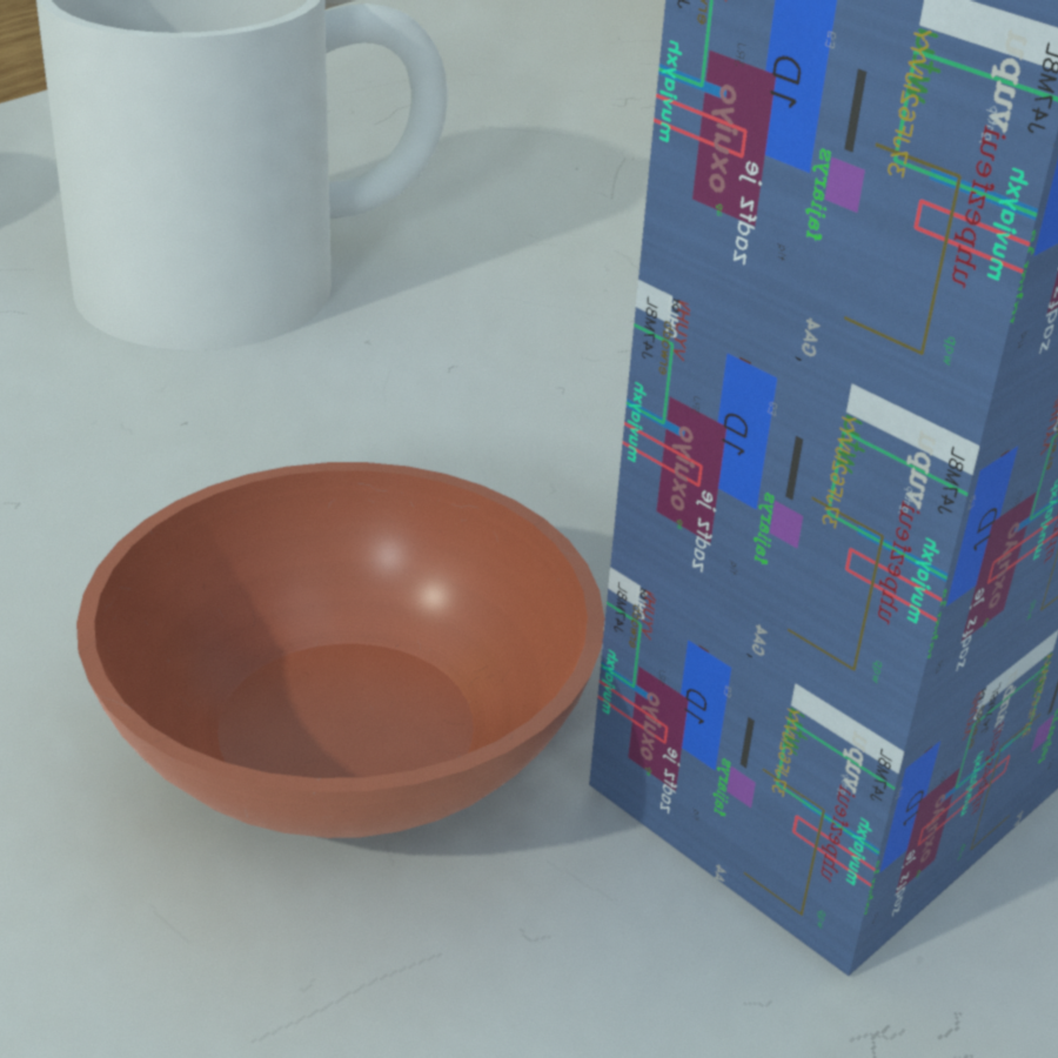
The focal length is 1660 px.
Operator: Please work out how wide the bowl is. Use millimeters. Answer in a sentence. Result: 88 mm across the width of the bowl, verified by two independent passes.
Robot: The true width of the bowl is 88 mm.
